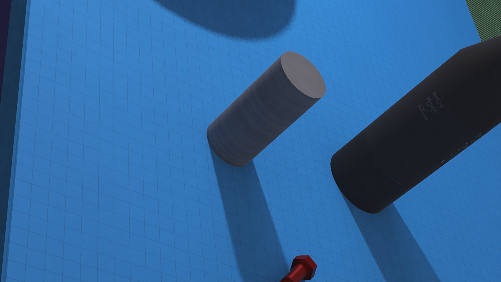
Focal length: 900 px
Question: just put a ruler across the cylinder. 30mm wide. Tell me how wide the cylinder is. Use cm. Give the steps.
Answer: Actual span ≈ 3.0 cm (as stated)
Answer: 3.0 cm
